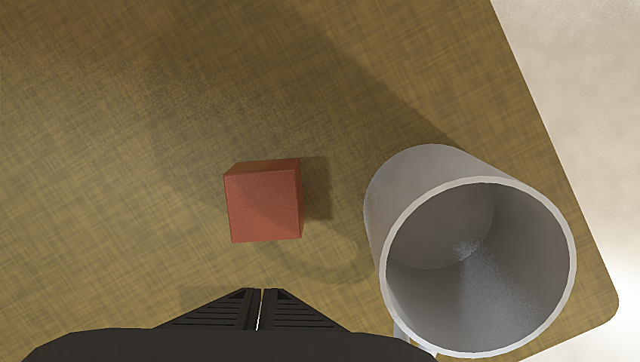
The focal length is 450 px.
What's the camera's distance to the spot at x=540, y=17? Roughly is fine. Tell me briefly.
28 centimeters.
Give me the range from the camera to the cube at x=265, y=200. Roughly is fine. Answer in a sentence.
It's about 26 centimeters away.
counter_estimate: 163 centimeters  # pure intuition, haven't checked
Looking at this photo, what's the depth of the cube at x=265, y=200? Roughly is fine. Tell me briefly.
Roughly 26 centimeters.
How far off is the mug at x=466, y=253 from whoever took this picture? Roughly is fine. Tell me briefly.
Depth: 31 centimeters.
